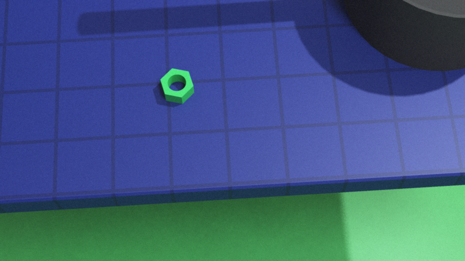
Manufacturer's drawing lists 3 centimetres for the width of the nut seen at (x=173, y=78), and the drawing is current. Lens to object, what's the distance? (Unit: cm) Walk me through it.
Real size ≈ 3.0 cm (given)
Endpoints: (163, 90), (191, 81)
Size in the image = √((191 − 163)² + (90 − 81)²) = 29 px
Focal length ≈ 800 px
Distance from the camera = focal length × real size ÷ size in the image = 800 × 3.0 ÷ 29 = 82.8 cm
